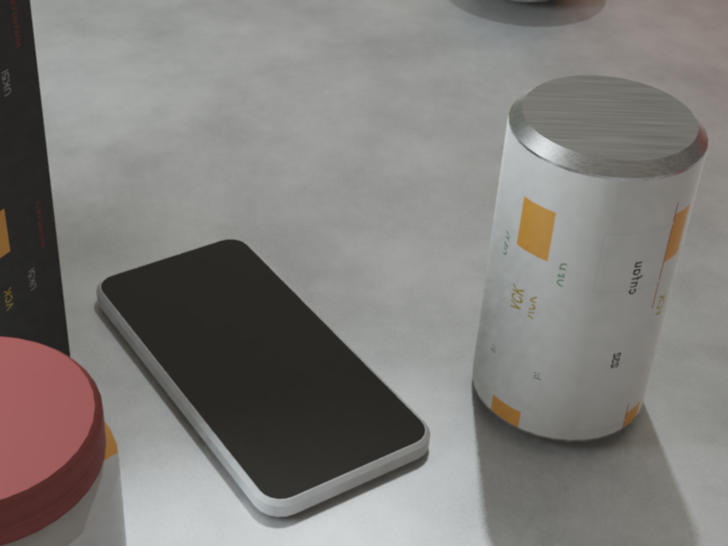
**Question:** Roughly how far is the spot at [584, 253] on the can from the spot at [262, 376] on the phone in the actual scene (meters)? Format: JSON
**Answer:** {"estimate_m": 0.135}

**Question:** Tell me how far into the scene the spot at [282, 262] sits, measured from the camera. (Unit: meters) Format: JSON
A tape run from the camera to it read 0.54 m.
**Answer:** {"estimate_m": 0.54}

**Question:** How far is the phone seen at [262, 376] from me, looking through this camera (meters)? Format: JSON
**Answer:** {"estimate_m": 0.466}

